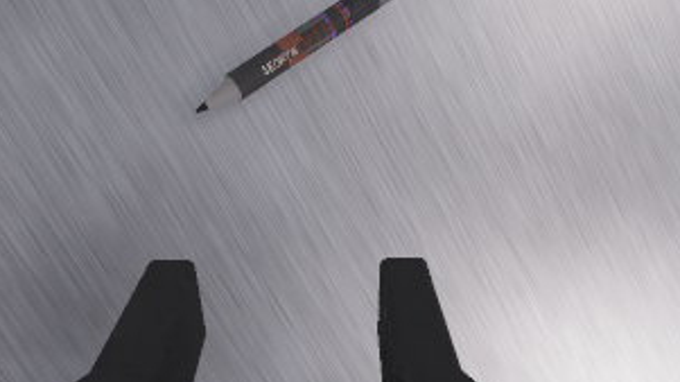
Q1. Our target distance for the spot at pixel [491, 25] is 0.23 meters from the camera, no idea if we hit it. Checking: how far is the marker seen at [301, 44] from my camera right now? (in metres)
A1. Along the camera's viewing axis, the marker seen at [301, 44] is 0.25 meters out.

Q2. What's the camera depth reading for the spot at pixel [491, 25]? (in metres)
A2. The z-distance from the camera to the spot at pixel [491, 25] is 0.298 meters.

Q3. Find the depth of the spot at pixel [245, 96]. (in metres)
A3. The spot at pixel [245, 96] sits 0.245 meters from the camera.

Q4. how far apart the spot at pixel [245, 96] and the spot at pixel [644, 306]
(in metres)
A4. The straight-line distance between the spot at pixel [245, 96] and the spot at pixel [644, 306] is 0.242 meters.

